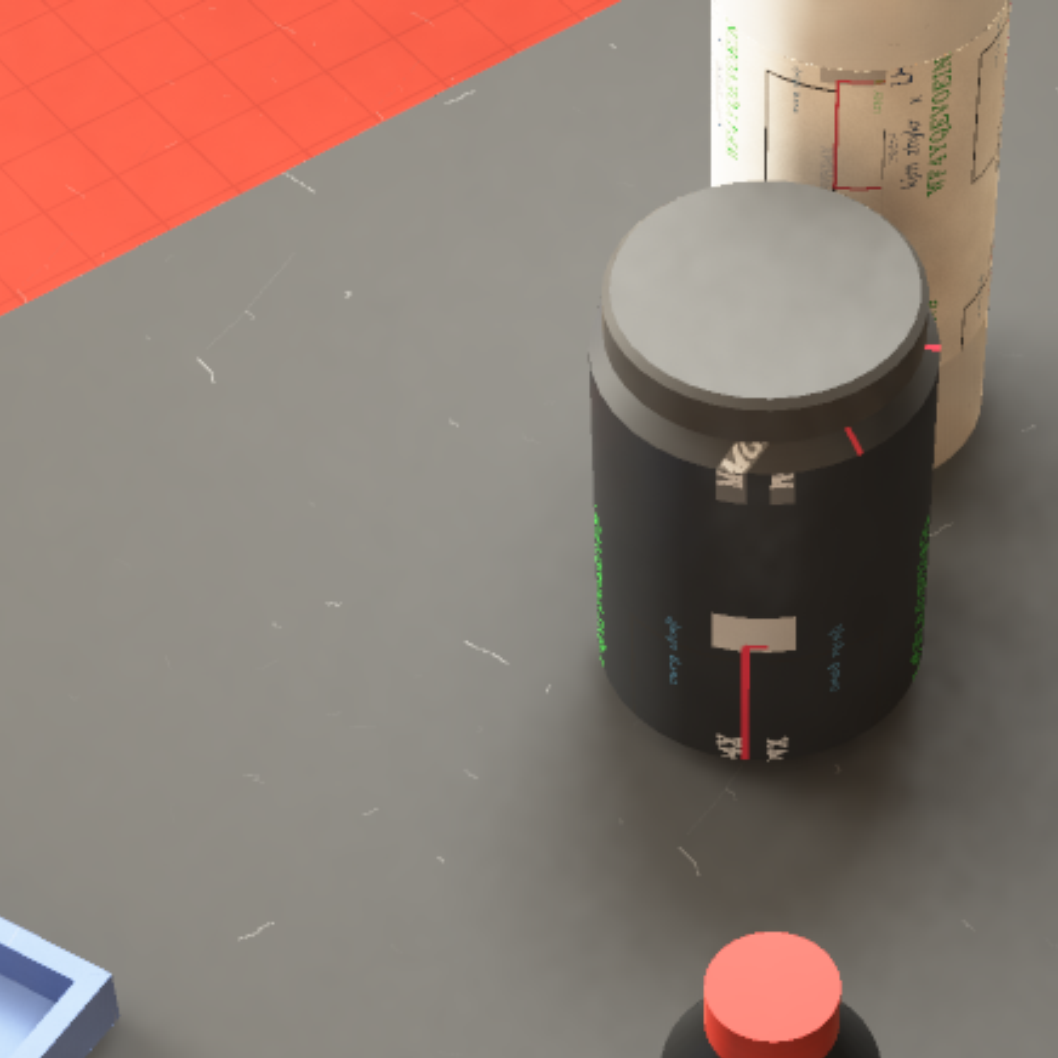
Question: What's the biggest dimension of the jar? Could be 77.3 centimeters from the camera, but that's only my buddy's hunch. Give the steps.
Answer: Distance from the camera ≈ 104.0 cm
Edges: (765, 180), (765, 758)
Size in pixels = 758 − 180 = 578 px
Focal length ≈ 4130 px
Actual size = distance from the camera × size in pixels ÷ focal length = 104.0 × 578 ÷ 4130 = 14.6 cm
